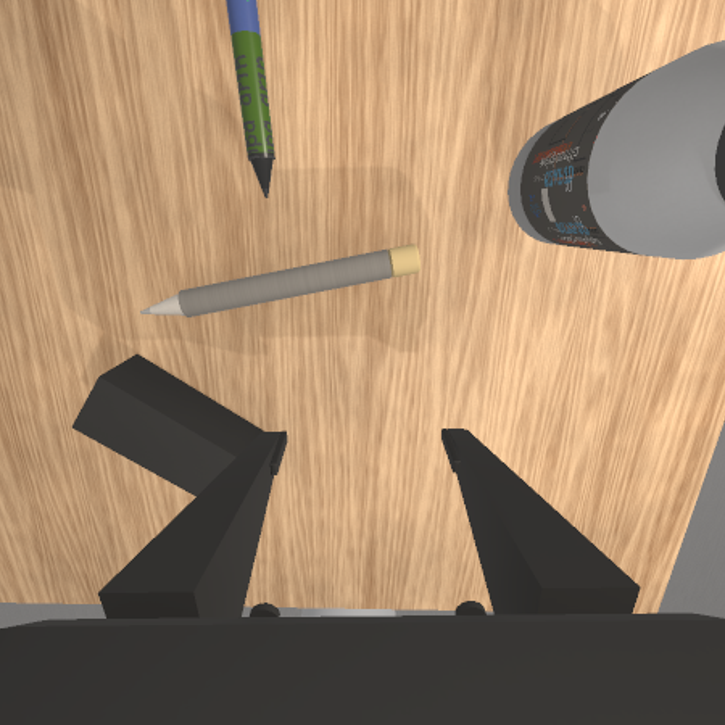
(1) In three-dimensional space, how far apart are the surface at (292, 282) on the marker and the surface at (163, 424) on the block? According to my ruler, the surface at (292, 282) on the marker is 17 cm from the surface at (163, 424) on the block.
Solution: 17 cm
